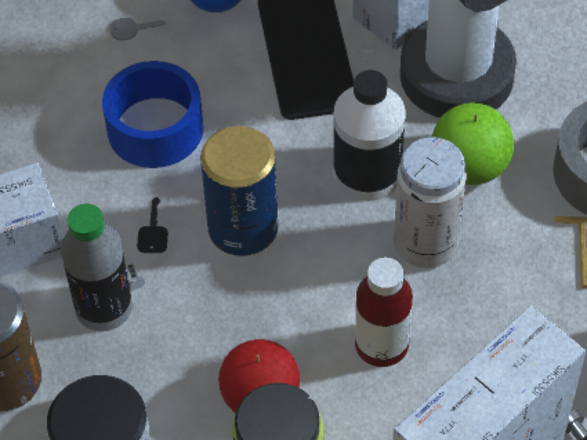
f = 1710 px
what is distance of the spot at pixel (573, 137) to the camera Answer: roughly 1.61m
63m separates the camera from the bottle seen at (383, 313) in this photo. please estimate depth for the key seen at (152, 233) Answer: roughly 1.61m
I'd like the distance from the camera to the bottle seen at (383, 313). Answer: That 63m doesn't fit this picture. I'd estimate 1.45m.
